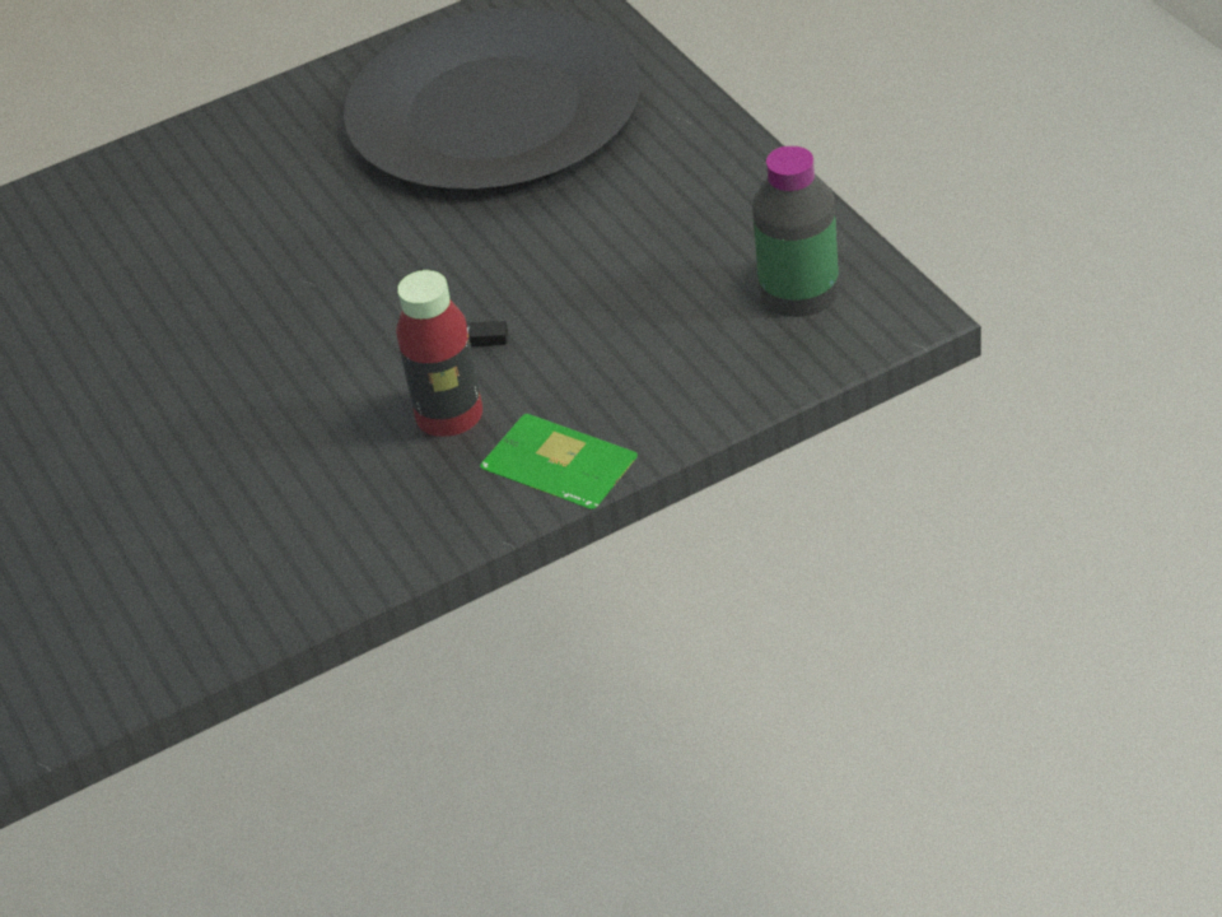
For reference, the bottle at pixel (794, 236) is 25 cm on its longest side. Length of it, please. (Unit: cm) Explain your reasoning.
Actual size ≈ 25.0 cm (your figure)
Answer: 25.0 cm
